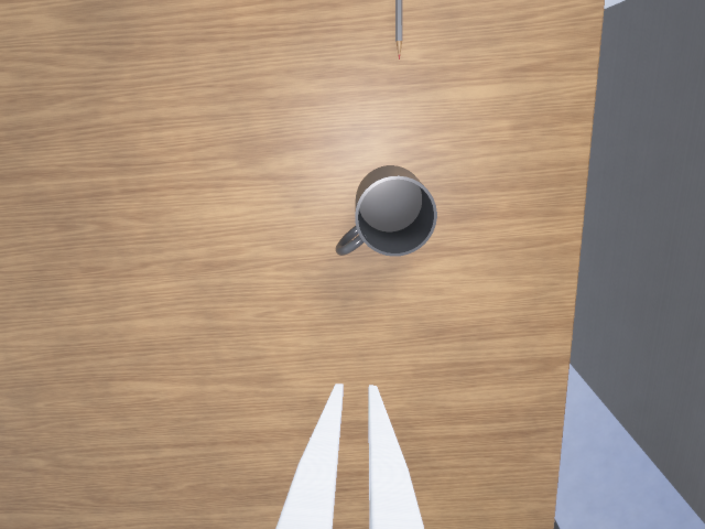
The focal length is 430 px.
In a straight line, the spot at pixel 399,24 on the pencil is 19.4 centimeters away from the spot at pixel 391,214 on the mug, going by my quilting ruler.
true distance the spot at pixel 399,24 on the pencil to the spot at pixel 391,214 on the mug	19.4 centimeters
